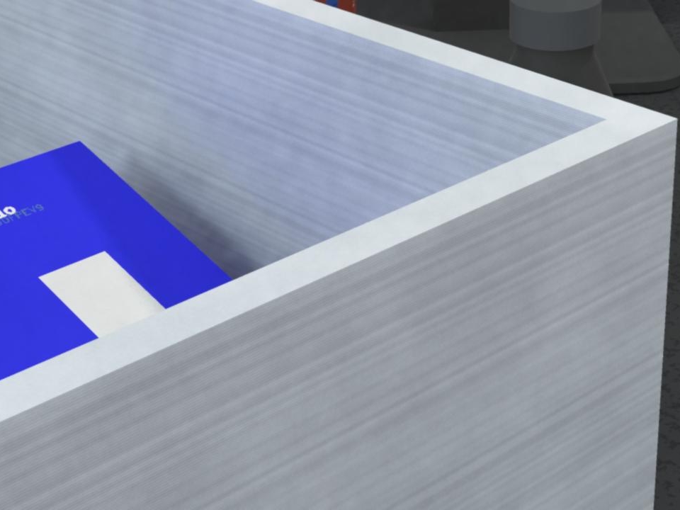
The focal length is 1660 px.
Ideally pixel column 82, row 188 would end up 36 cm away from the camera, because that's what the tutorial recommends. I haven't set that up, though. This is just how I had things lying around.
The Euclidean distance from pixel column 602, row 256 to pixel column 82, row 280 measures 18.8 cm.
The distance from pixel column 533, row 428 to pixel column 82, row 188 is 21.1 cm.
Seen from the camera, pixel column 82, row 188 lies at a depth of 58.9 cm.
